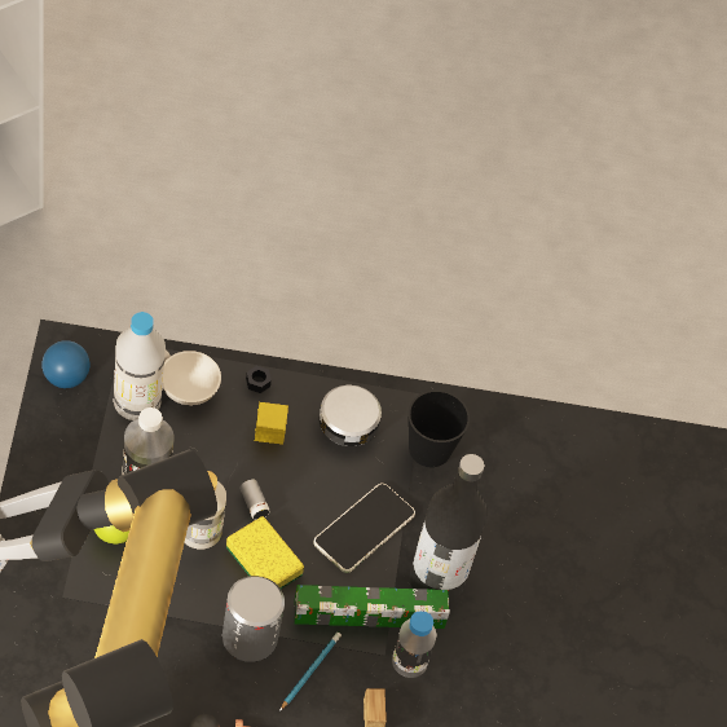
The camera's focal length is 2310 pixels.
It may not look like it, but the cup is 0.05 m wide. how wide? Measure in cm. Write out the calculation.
Physical span = 5.0 cm (your figure)
So the width is 5.0 cm.
